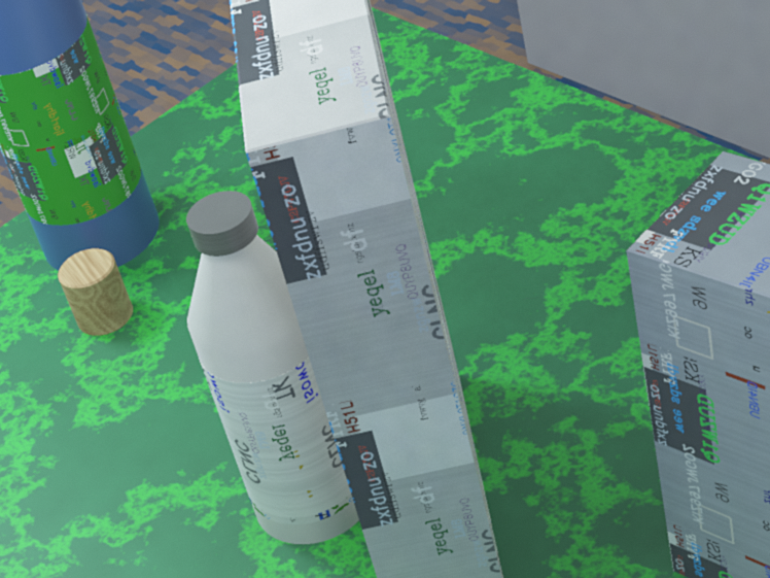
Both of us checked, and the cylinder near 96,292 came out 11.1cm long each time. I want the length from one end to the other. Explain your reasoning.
True size = 11.1 cm (from the question)
There's nothing to calculate: the length is 11.1 cm.
